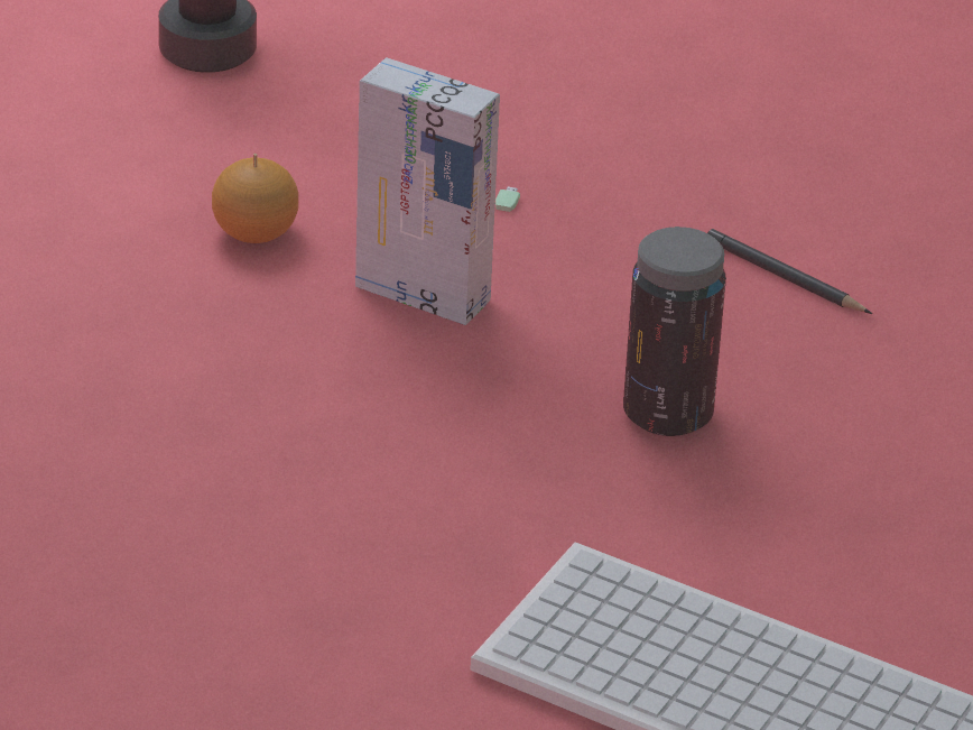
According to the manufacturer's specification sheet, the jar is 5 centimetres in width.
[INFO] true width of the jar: 5 centimetres.
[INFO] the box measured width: 8 centimetres.
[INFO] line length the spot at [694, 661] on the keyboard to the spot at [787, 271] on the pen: 37 centimetres.
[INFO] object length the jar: 12 centimetres.
